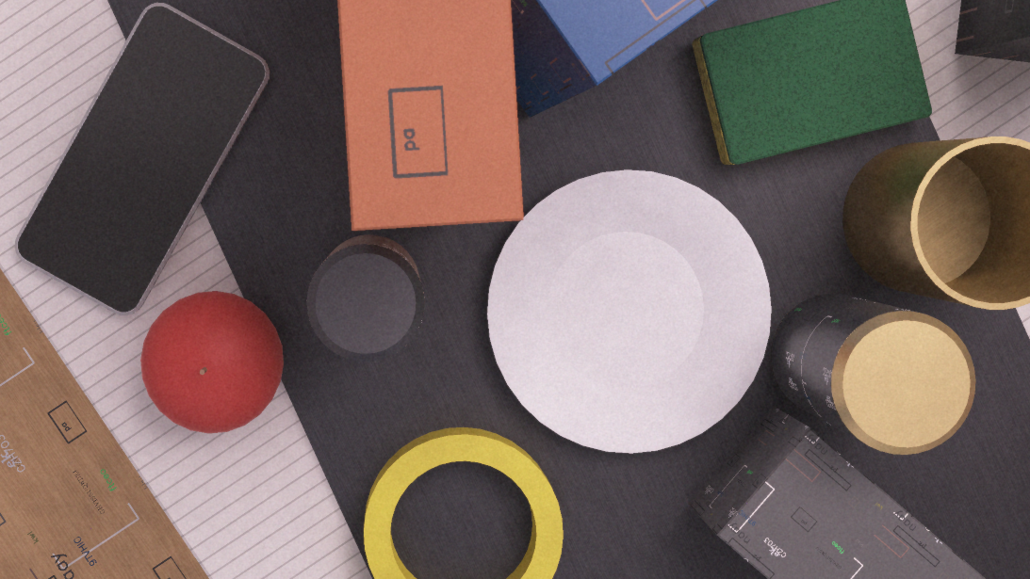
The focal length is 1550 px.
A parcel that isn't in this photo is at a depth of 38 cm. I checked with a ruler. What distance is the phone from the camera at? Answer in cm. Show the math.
Actual size ≈ 15.6 cm
Edge pixels: (70, 287), (214, 30)
Size in the image = √((214 - 70)² + (287 - 30)²) = 295 px
Distance from the camera = focal length × actual size / size in the image = 1550 × 15.6 / 295 = 82.0 cm
